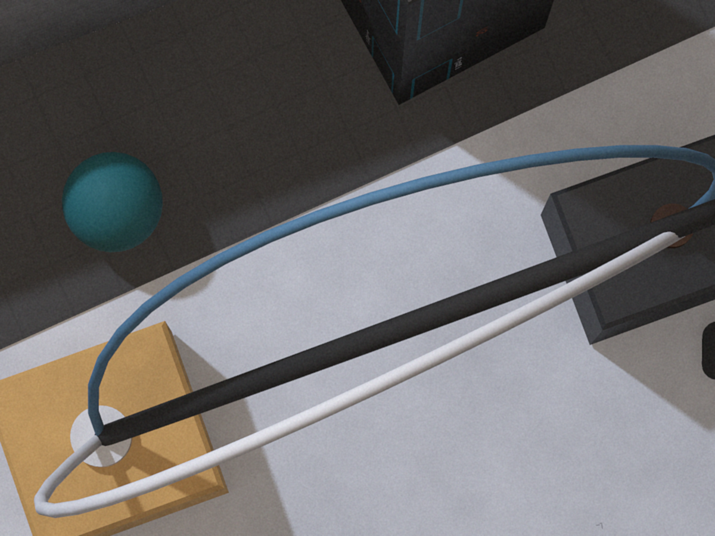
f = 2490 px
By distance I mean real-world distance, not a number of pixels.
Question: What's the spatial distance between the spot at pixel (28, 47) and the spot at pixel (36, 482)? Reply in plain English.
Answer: Measured in 3D, the distance from the spot at pixel (28, 47) to the spot at pixel (36, 482) is 0.192 m.

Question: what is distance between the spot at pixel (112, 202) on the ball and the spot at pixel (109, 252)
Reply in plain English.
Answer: The distance from the spot at pixel (112, 202) on the ball to the spot at pixel (109, 252) is 0.029 m.

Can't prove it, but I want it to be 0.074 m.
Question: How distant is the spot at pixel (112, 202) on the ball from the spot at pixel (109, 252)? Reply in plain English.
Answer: Between the spot at pixel (112, 202) on the ball and the spot at pixel (109, 252), the distance is 0.029 m.

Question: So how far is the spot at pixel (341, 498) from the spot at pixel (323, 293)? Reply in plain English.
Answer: Measured in 3D, the distance from the spot at pixel (341, 498) to the spot at pixel (323, 293) is 0.089 m.

